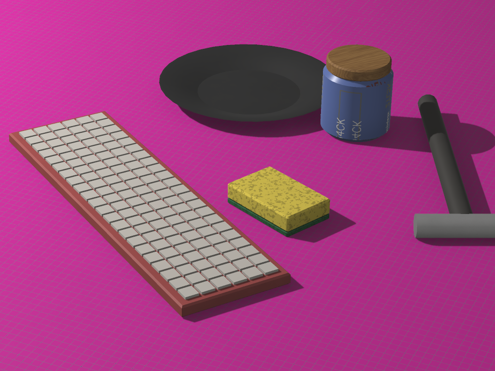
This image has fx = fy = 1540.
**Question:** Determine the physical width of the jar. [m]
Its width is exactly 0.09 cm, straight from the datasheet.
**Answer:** It looks closer to 0.09 metres, so I'd double-check that 0.09 cm.

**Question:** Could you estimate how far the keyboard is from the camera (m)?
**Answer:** 1.7 metres

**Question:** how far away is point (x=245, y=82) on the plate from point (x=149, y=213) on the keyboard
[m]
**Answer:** 0.38 metres

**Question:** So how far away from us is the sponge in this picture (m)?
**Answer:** 1.71 metres

